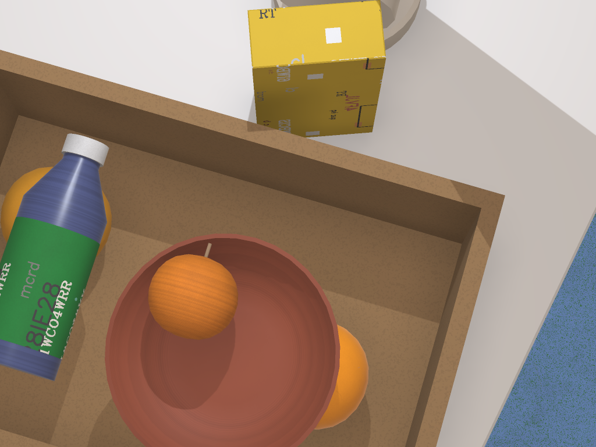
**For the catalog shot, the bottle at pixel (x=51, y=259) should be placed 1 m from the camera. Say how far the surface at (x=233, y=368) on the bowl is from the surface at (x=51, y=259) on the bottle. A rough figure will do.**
Around 0.15 m.

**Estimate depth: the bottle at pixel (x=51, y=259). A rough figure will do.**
It's 0.95 m away.

